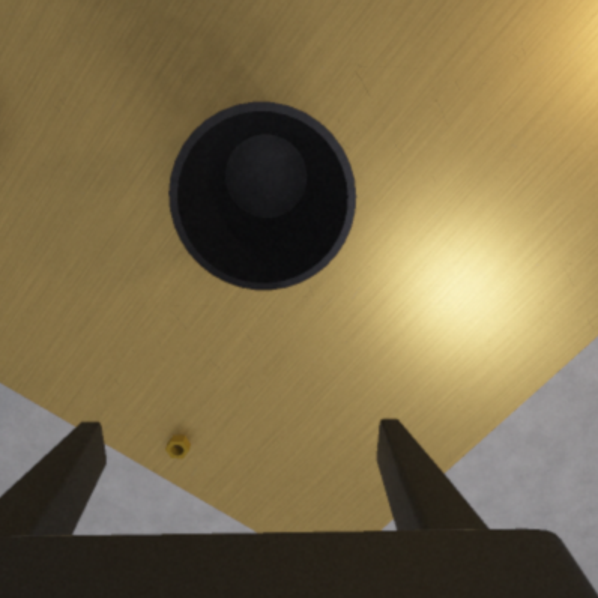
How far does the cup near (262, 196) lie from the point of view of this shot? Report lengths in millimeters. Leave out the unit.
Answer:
248
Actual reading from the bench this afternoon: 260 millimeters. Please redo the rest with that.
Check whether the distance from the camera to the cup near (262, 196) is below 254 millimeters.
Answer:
No
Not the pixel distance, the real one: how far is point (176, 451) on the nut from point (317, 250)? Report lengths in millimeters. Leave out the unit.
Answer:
190
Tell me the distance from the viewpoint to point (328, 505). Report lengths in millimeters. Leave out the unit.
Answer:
343
